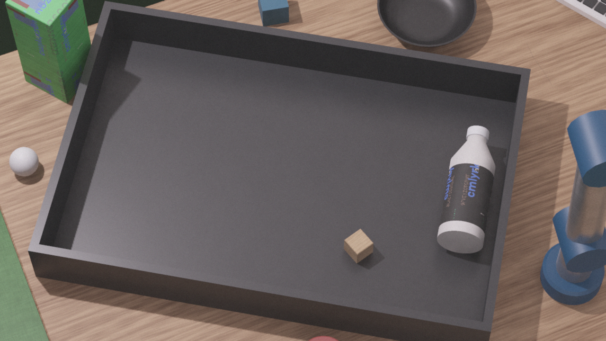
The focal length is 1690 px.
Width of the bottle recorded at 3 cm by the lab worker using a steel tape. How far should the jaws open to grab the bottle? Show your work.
True span ≈ 3.0 cm (your figure)
No estimate is needed, so the answer is 3.0 cm.
